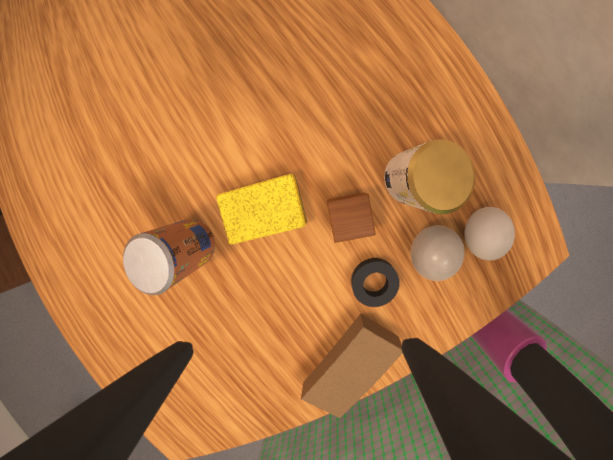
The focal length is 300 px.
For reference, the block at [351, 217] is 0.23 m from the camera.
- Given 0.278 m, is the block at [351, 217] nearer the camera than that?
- Yep.
